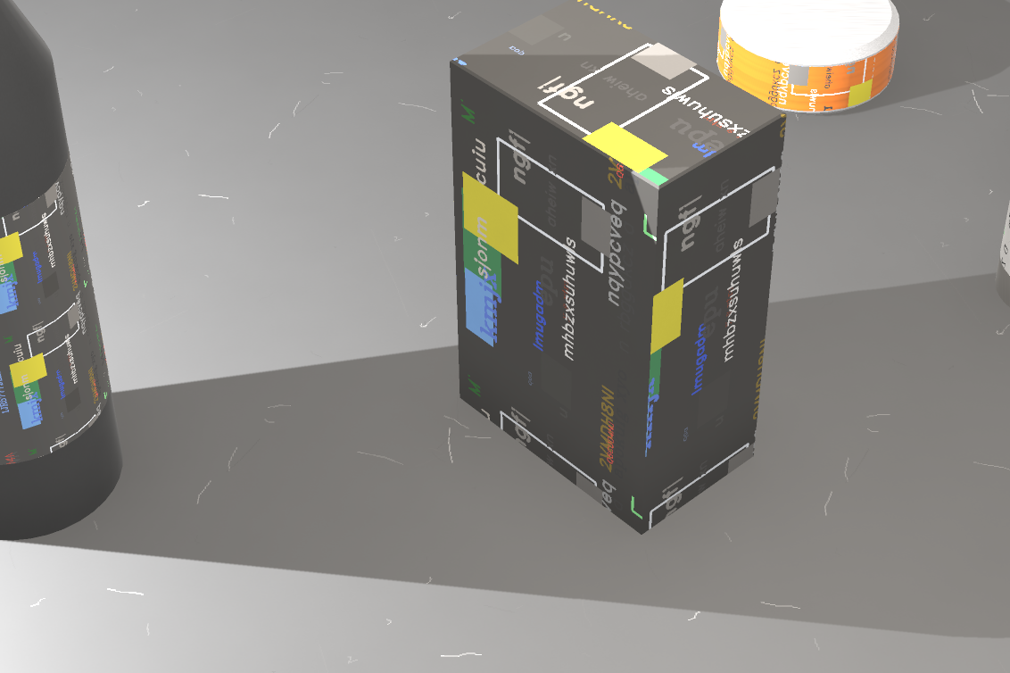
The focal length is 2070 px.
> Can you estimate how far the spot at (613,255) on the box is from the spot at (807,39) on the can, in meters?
0.302
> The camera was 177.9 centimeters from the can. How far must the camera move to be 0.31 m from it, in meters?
1.469
